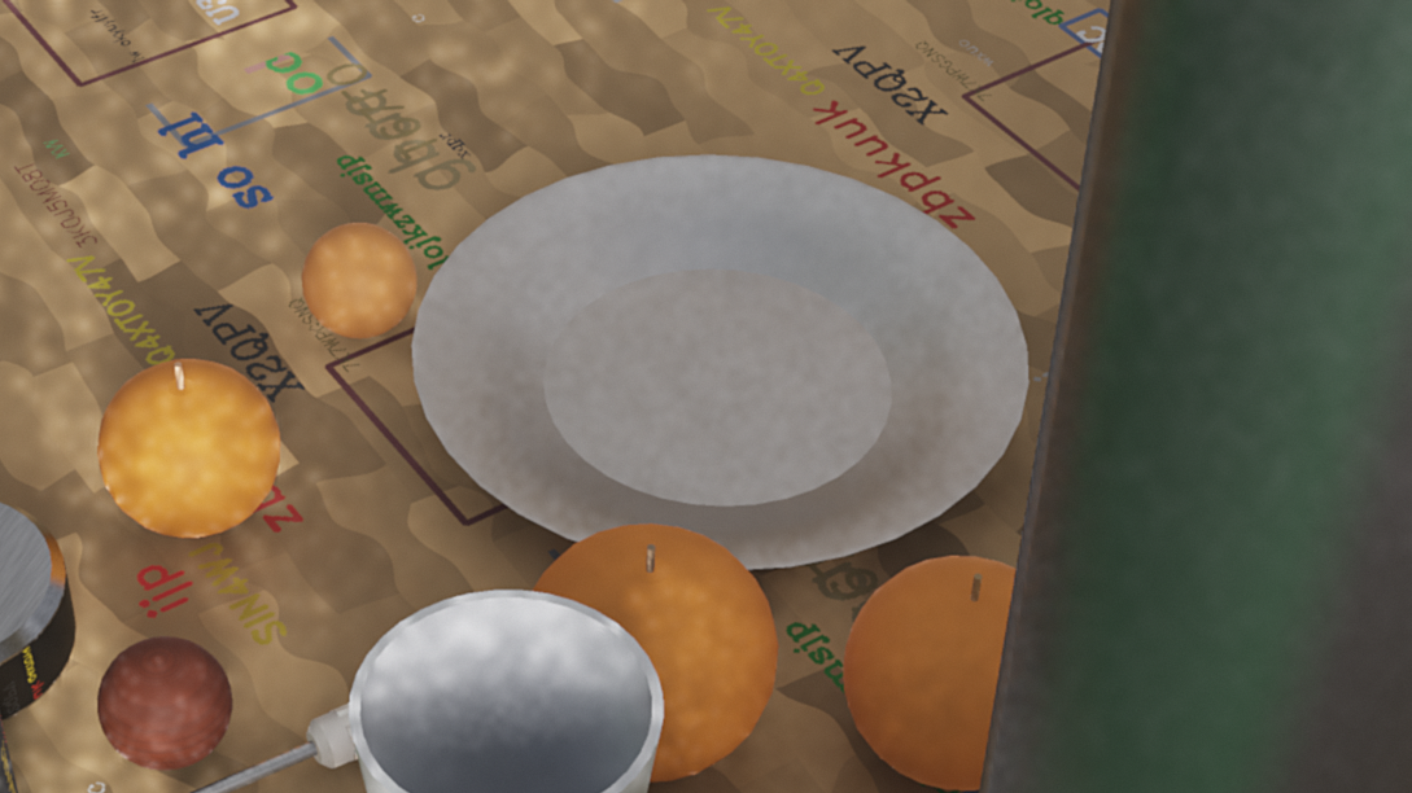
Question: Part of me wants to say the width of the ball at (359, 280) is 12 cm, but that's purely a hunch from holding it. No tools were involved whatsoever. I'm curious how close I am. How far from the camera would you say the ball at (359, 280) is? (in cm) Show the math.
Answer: Actual size ≈ 4.2 cm
Edge pixels: (318, 240), (399, 320)
Apparent size = √((399 - 318)² + (320 - 240)²) = 114 px
Focal length ≈ 2670 px
Depth = focal length × actual size / apparent size = 2670 × 4.2 / 114 = 98.4 cm
